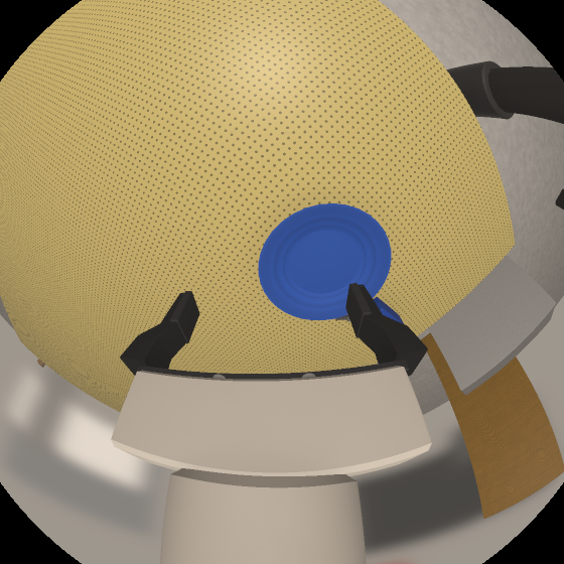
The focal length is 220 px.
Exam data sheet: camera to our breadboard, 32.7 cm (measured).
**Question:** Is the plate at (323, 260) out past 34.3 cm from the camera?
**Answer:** no

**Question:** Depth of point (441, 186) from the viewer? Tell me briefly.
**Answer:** Depth: 20.7 cm.

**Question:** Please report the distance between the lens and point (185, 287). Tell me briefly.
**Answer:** I'd estimate 29.4 cm.

